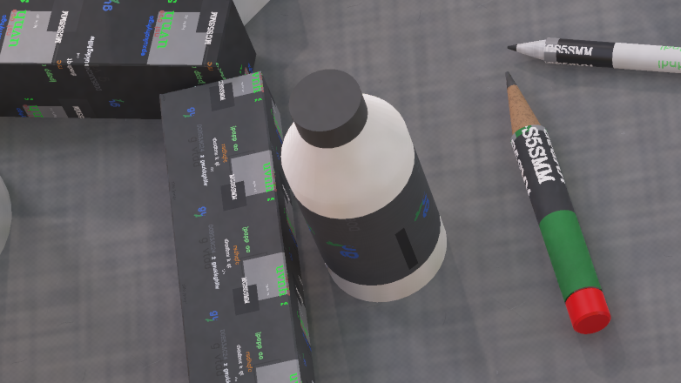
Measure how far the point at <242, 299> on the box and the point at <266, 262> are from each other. roughly 0.02m
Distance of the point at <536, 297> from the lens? roughly 1.21m
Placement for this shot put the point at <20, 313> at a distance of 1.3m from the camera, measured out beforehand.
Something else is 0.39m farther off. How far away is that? 1.69m
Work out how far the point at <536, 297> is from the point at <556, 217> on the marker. roughly 0.04m
